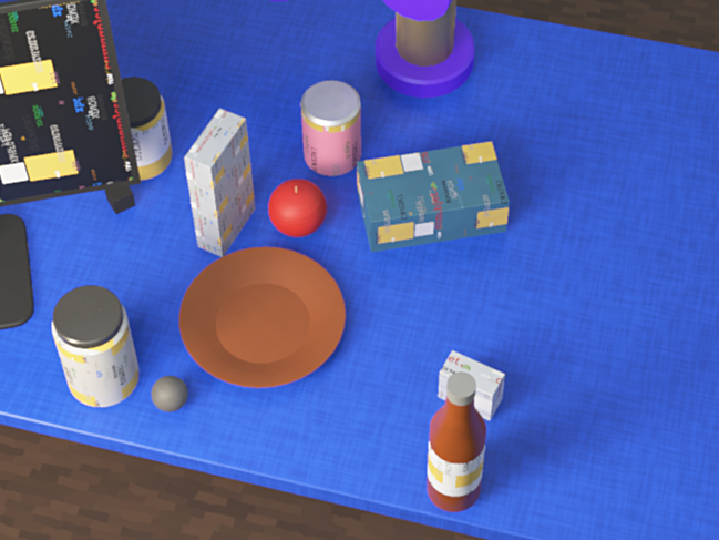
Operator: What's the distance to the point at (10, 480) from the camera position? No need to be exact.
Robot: About 2.9 meters from the camera.
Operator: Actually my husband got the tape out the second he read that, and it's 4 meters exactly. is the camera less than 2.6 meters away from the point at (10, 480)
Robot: Nope.
